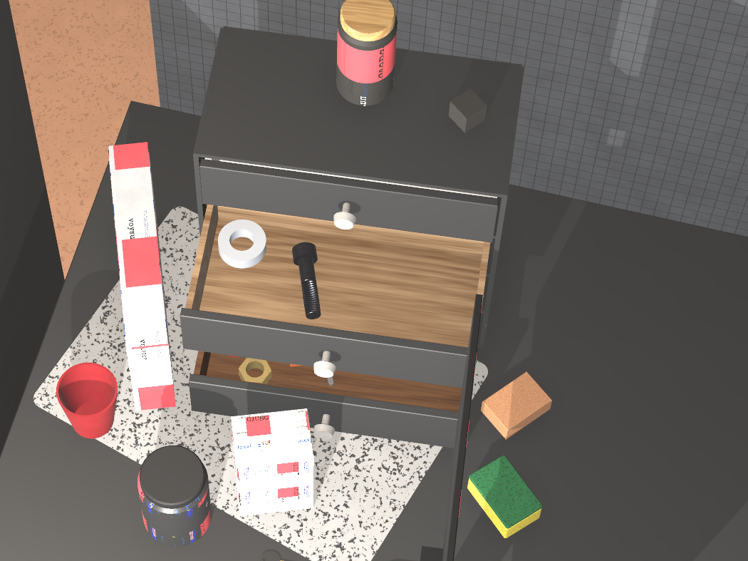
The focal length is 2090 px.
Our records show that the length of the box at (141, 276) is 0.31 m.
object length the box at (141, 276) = 0.31 m
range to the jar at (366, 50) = 2.16 m
